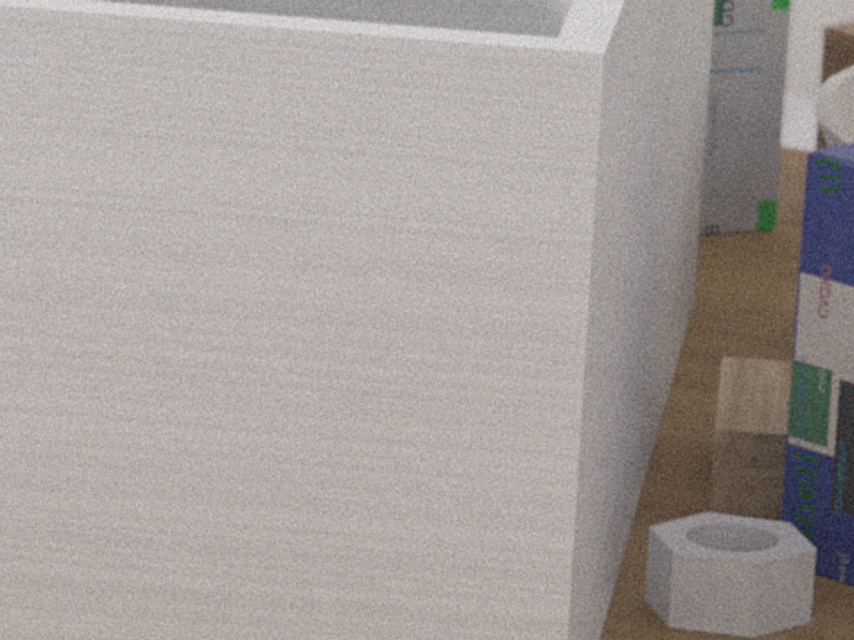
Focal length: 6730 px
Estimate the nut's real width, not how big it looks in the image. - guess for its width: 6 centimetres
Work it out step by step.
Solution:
Depth ≈ 115.8 cm
Endpoints: (646, 569), (812, 581)
Size in the image = √((812 - 646)² + (581 - 569)²) = 166 px
Real size = depth × size in the image / focal length = 115.8 × 166 / 6730 = 2.9 cm
